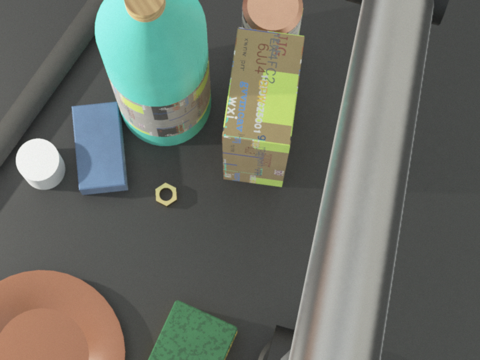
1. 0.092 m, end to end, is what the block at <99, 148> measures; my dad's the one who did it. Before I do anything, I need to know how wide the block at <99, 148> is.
0.049 m
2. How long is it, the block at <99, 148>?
0.092 m
